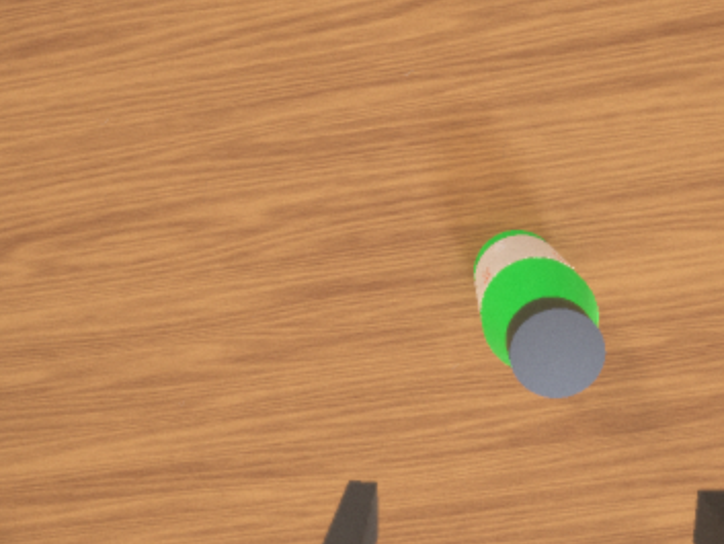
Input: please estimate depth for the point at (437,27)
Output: 23.1 centimetres
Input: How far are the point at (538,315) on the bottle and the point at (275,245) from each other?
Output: 15.6 centimetres
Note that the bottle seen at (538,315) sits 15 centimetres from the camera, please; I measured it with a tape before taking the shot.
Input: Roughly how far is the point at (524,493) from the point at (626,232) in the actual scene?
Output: 15.3 centimetres
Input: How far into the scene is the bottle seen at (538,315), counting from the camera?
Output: 15 centimetres
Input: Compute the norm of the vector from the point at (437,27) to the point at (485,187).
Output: 7.6 centimetres
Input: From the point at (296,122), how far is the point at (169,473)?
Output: 20.7 centimetres
